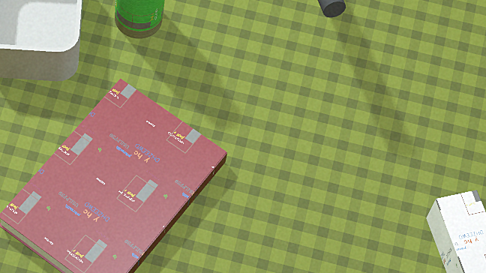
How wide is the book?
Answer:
Approx. 0.13 metres.
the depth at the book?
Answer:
Approx. 1.5 metres.
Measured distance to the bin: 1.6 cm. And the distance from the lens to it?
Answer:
I think there's been a mix-up: it looks like 1.62 metres, not 1.6 cm.
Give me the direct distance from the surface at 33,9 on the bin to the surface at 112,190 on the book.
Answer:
Approx. 0.22 metres.
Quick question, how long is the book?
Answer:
Approx. 0.19 metres.
